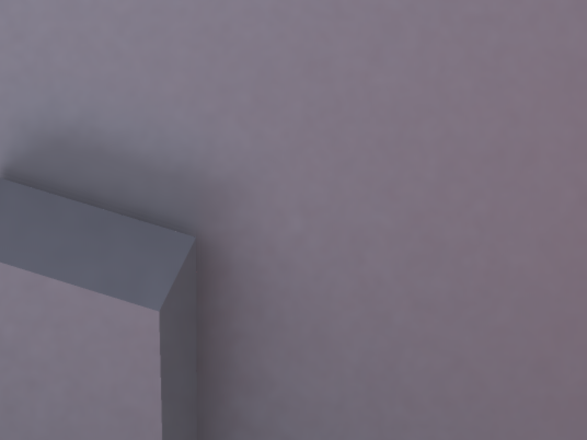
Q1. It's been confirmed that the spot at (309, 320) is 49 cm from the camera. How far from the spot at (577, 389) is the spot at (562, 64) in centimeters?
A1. About 8.4 centimetres.

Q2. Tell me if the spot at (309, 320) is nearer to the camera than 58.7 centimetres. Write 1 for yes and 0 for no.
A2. 1

